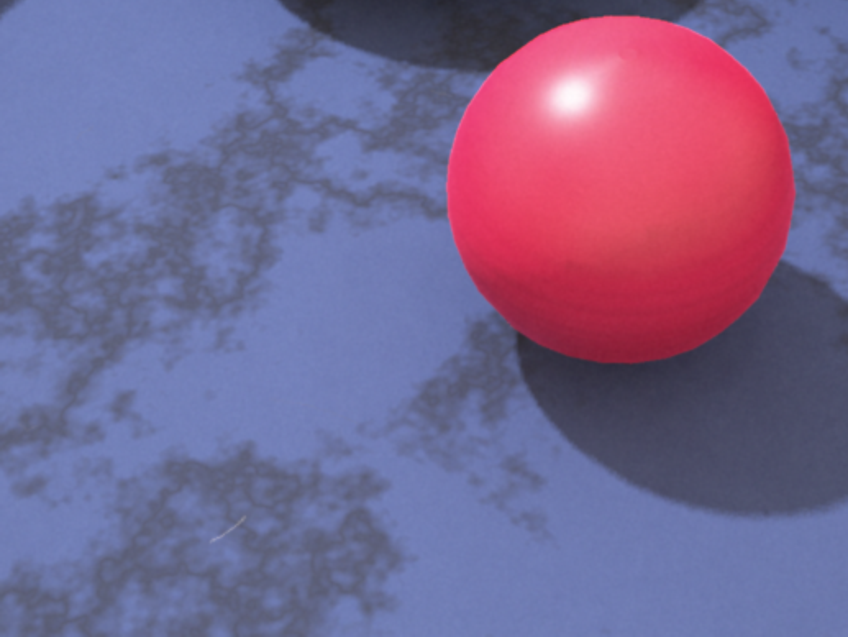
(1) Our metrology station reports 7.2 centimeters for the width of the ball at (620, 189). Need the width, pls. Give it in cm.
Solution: 7.2 centimeters
